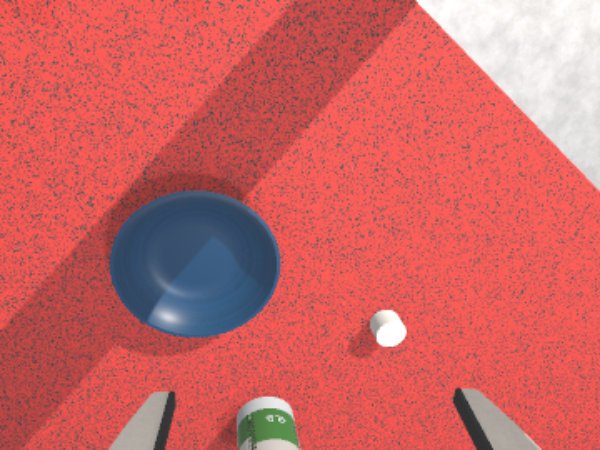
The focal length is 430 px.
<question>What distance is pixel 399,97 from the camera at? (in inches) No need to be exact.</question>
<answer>~13 inches.</answer>
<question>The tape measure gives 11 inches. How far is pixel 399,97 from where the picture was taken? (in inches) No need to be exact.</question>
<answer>11 inches.</answer>
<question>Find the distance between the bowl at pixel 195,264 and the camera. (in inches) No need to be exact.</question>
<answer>~12 inches.</answer>
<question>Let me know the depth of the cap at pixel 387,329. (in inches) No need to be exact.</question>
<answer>~13 inches.</answer>
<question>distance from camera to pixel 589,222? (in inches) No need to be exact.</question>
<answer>~14 inches.</answer>
